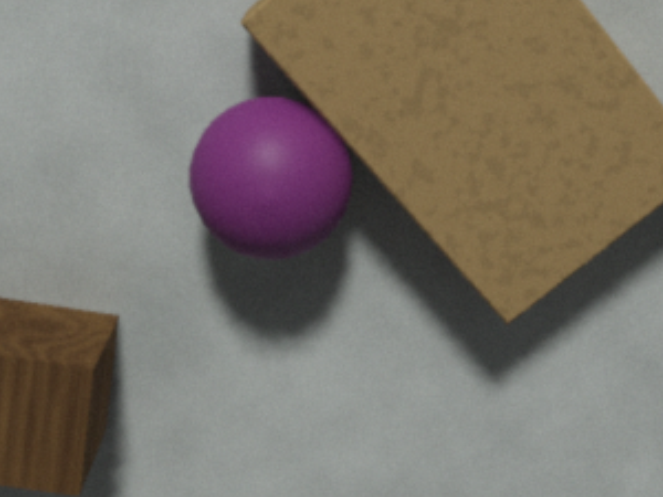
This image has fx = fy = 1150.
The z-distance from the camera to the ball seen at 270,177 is 28.3 cm.
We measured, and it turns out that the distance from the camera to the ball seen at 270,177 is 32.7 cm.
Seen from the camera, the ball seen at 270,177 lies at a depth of 32.7 cm.
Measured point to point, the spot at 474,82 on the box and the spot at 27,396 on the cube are 16.4 cm apart.
